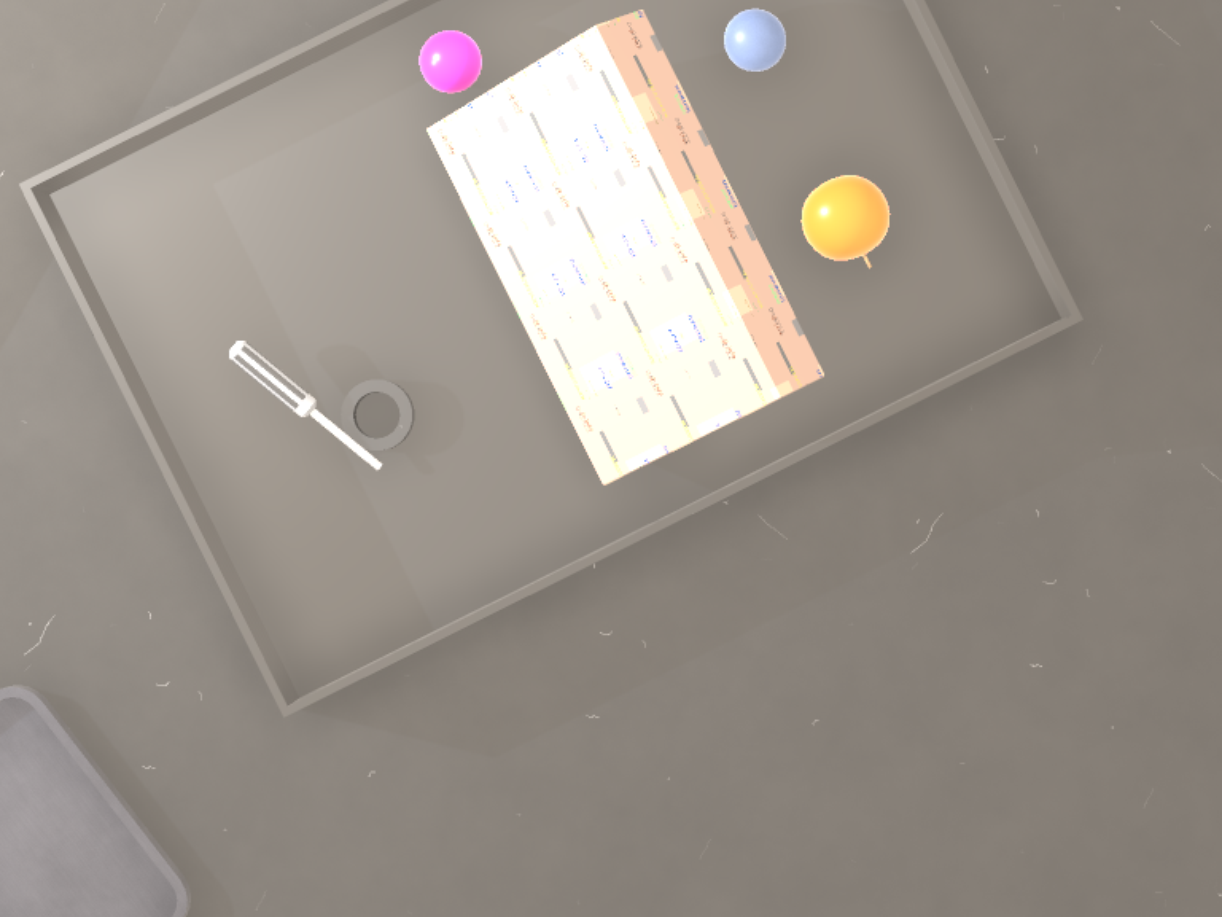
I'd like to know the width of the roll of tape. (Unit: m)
0.05 metres.
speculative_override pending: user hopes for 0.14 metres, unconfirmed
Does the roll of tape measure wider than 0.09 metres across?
No.
